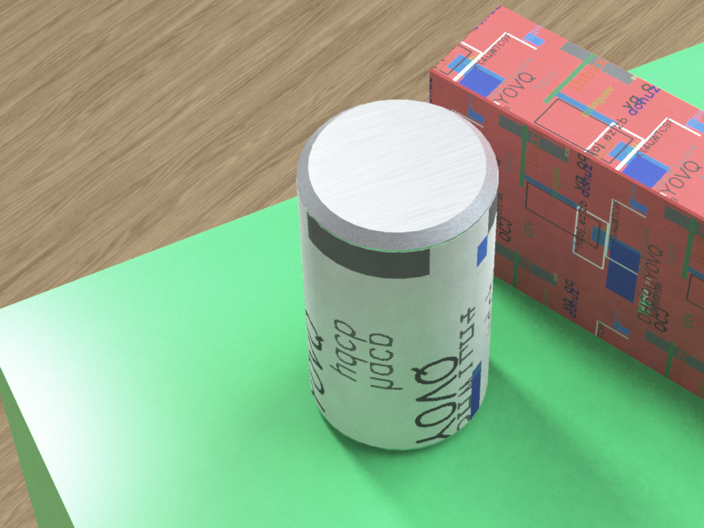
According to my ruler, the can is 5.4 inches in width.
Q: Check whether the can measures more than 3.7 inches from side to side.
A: Yes.
